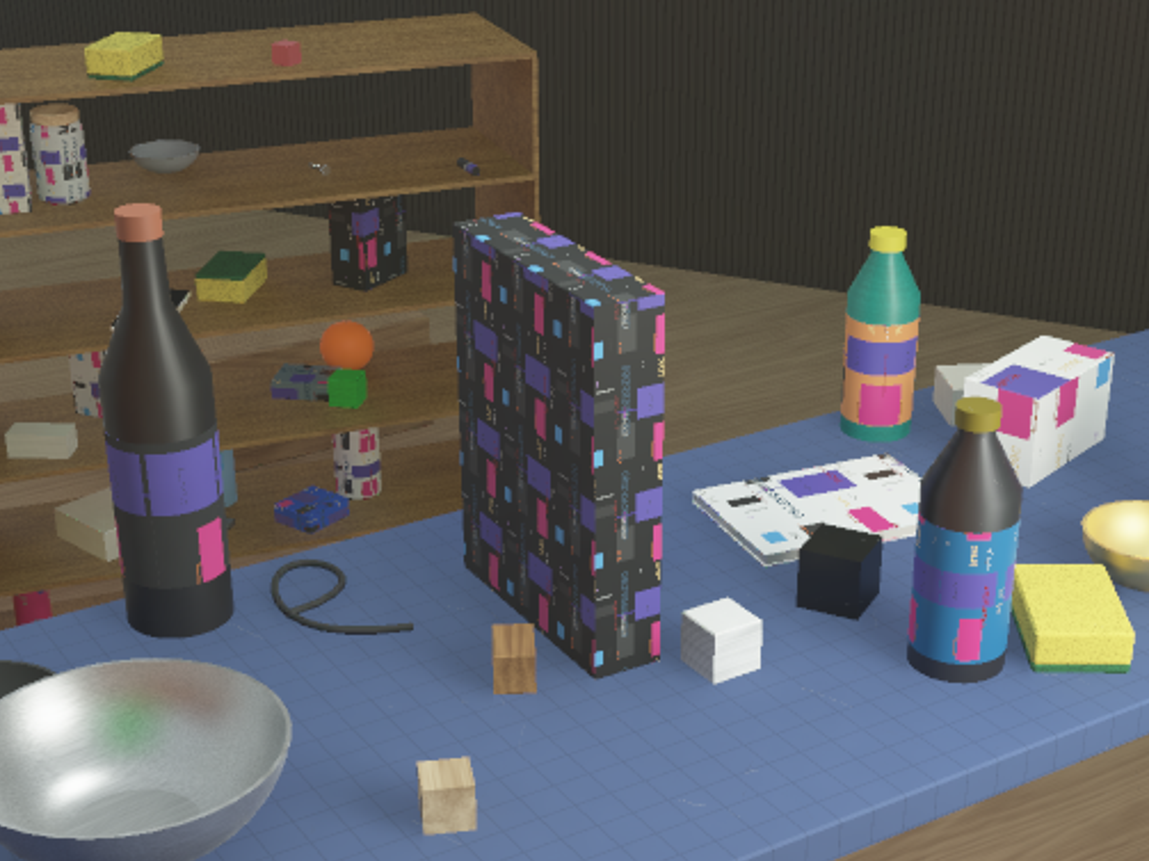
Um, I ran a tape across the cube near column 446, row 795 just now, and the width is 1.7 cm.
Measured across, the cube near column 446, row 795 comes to 1.7 cm.
